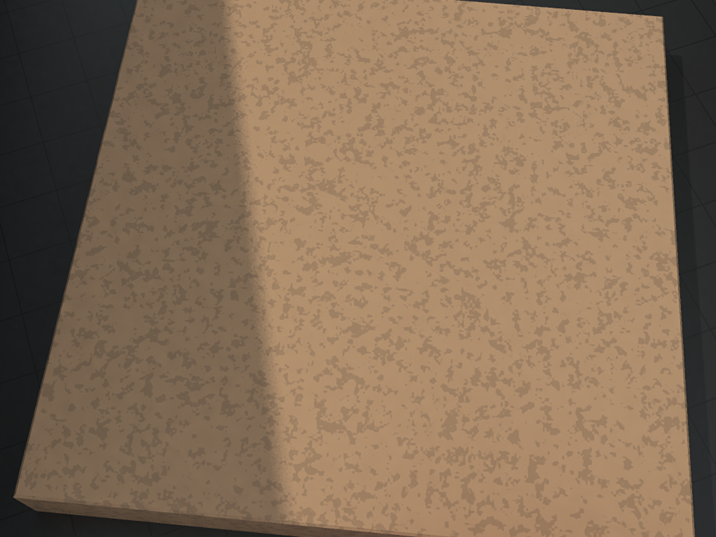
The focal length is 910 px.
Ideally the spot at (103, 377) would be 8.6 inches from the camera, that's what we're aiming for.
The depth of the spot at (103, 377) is 10.9 inches.
